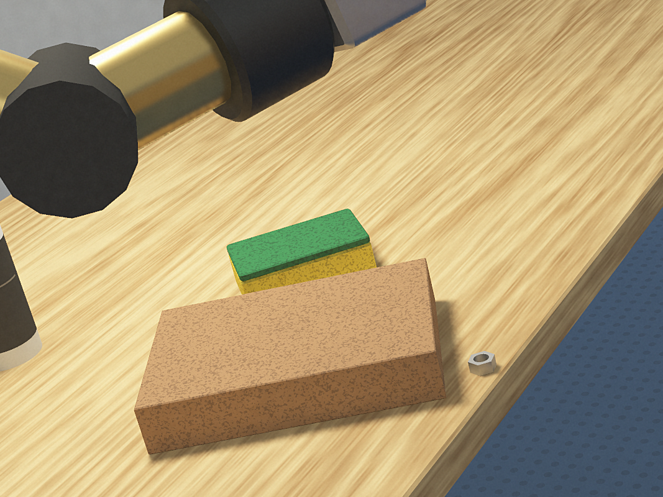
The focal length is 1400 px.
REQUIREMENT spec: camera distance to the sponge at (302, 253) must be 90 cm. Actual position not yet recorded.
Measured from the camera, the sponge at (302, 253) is 108.3 cm away.
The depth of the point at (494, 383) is 91 cm.
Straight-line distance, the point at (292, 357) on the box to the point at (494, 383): 13.4 cm.
